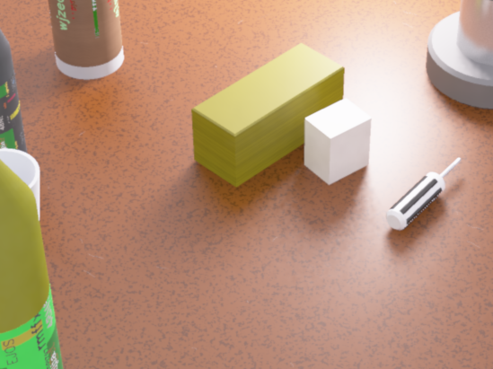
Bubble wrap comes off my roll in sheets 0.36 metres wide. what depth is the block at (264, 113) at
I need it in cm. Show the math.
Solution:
Real size: about 8.2 cm
Edge pixels: (246, 76), (292, 150)
Size in pixels = sqrt((292 - 246)^2 + (150 - 76)^2) = 87 px
Focal length: about 1440 px
Depth = focal length * real size / size in pixels = 1440 * 8.2 / 87 = 135.7 cm
